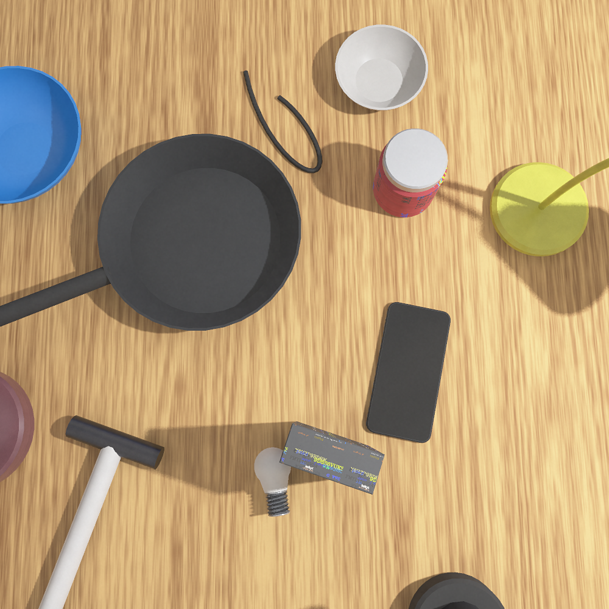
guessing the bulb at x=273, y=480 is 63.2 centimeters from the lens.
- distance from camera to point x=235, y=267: 77.8 centimeters
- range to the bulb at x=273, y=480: 70.1 centimeters
